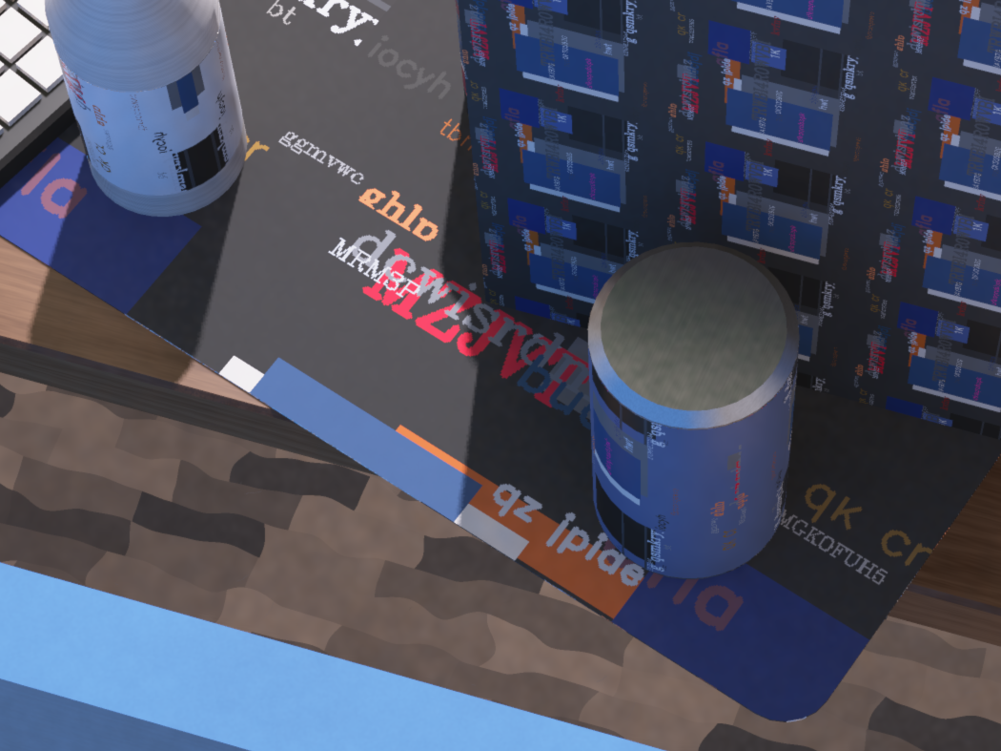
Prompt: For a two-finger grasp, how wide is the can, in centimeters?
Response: Maybe 6.4 centimetres.

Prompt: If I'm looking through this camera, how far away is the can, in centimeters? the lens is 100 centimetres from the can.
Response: 100 centimetres.

